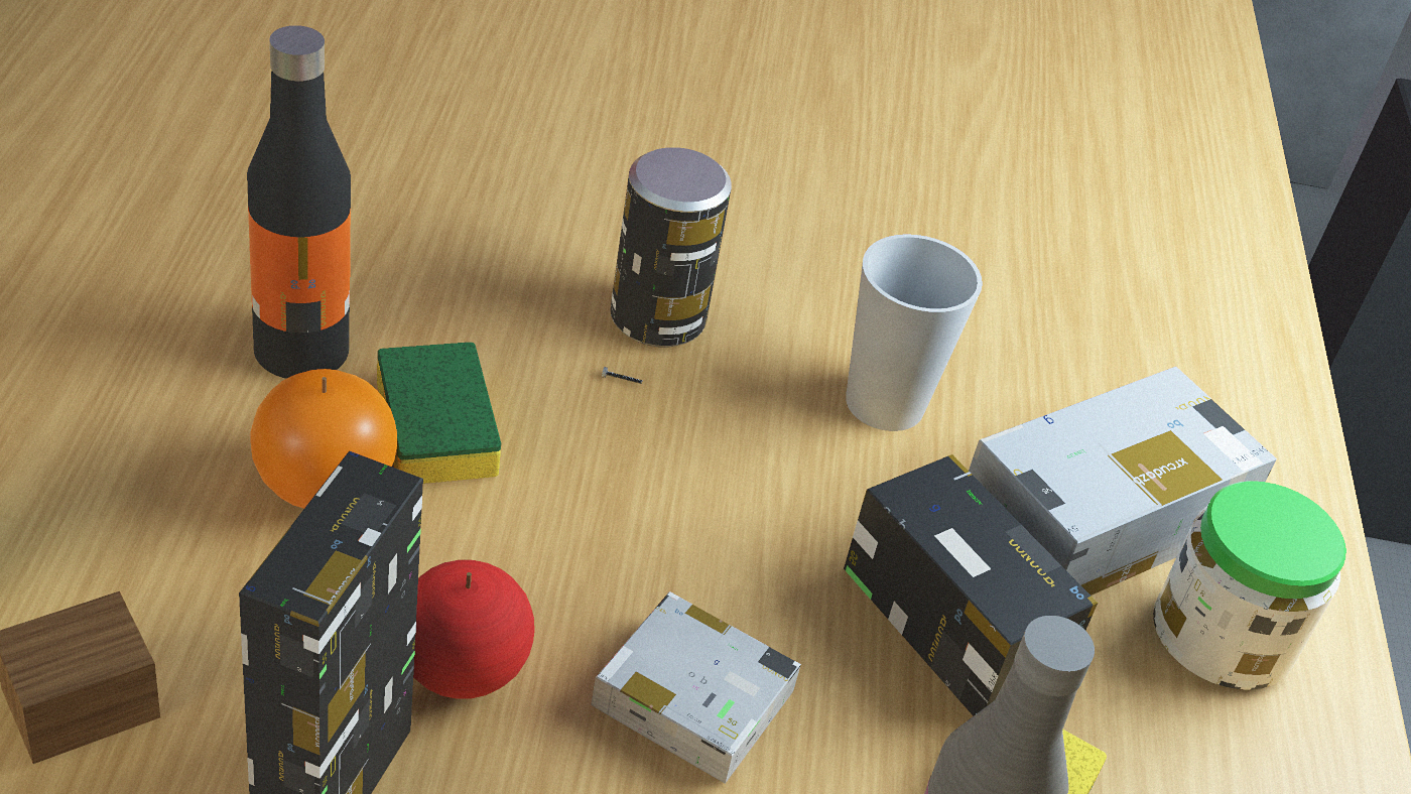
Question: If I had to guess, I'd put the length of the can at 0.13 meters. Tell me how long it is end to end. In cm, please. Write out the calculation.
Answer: Depth ≈ 118.5 cm
Edge pixels: (652, 346), (685, 148)
Size in pixels = √((685 − 652)² + (346 − 148)²) = 201 px
Focal length ≈ 1810 px
Physical size = depth × size in pixels / focal length = 118.5 × 201 / 1810 = 13.2 cm
